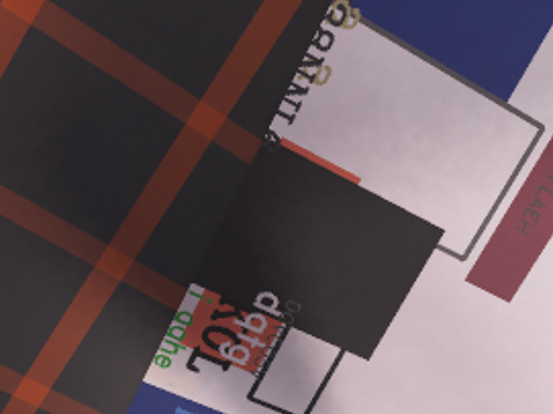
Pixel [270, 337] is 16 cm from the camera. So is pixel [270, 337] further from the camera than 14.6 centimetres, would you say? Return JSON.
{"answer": true}
